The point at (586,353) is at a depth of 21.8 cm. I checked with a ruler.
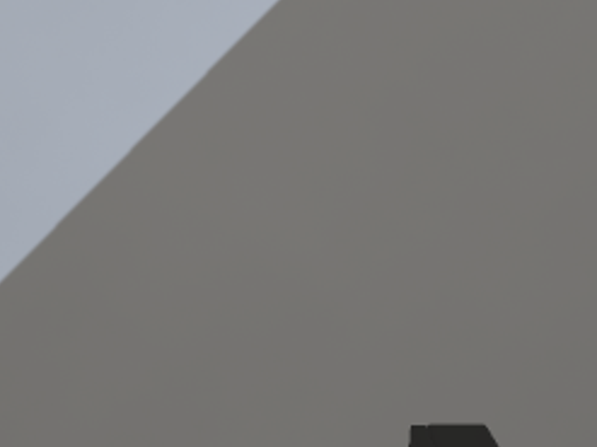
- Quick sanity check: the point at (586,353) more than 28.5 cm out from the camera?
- no
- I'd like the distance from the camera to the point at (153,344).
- 21.5 cm
